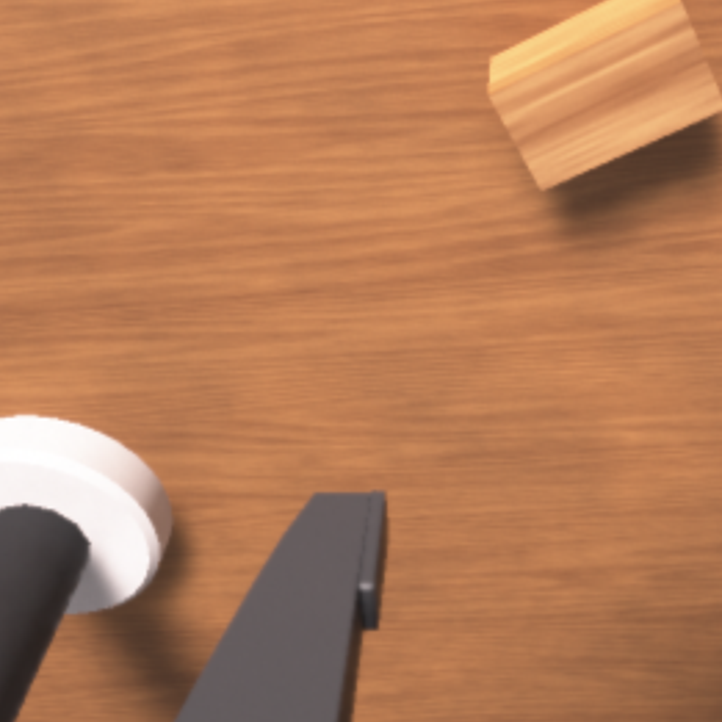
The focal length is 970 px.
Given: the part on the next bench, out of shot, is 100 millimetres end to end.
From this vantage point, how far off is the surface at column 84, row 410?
378 millimetres
